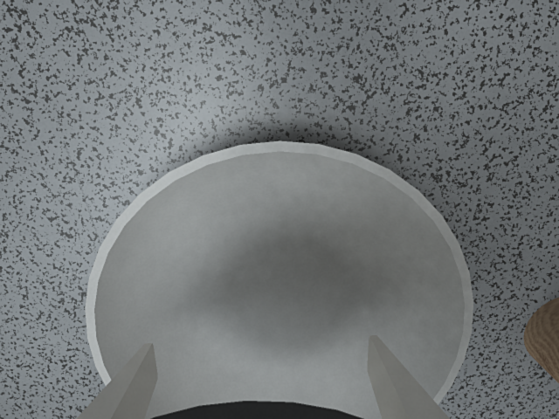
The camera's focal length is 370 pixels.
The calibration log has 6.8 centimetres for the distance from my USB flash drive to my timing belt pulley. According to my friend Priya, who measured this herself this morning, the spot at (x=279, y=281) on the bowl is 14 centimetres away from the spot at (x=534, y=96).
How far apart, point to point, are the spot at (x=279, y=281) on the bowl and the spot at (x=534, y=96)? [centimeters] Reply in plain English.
Going straight from the spot at (x=279, y=281) on the bowl to the spot at (x=534, y=96) covers 14 centimetres.
